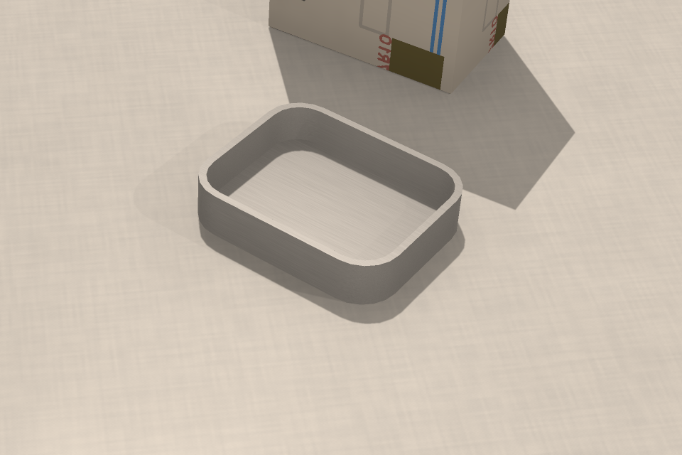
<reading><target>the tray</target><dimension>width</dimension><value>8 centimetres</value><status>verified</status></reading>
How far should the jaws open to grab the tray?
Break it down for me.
Physical span ≈ 8.0 cm (given)
There's nothing to calculate: the width is 8.0 cm.
